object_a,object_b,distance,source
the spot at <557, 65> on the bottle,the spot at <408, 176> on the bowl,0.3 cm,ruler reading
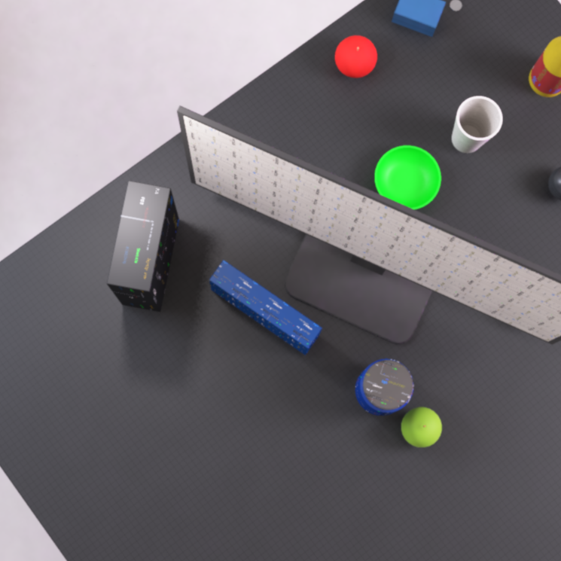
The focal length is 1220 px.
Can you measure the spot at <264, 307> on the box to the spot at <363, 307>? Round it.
0.2 m
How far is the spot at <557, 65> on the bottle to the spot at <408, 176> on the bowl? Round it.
It looks closer to 0.3 m, so I'd double-check that 0.3 cm.
